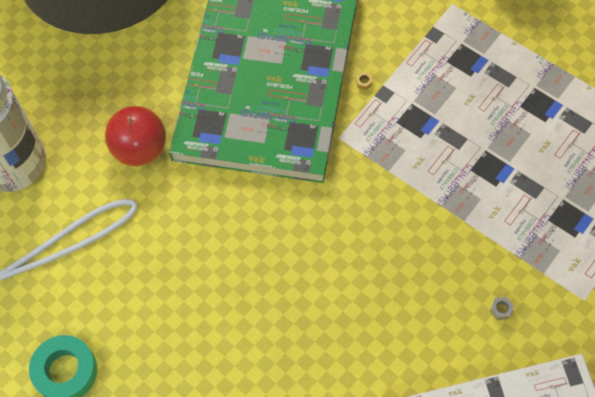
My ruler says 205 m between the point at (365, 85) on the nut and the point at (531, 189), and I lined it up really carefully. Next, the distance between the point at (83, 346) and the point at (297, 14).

It's about 422 millimetres.

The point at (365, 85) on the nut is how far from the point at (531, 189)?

Roughly 205 millimetres. The 205 m figure must have the wrong number or unit.

